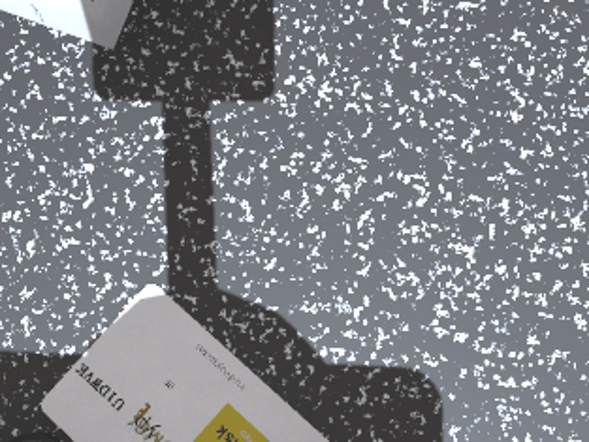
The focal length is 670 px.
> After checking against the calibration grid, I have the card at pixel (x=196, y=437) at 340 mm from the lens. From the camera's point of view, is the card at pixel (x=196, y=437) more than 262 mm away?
Yes
